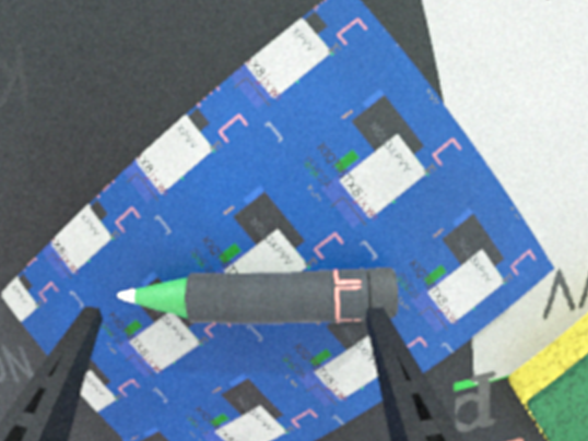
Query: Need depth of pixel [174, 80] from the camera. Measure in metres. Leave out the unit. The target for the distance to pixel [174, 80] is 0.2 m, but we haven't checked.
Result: 0.153
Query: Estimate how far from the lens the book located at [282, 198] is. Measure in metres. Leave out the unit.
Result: 0.148
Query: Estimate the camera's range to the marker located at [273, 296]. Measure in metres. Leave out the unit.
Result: 0.138
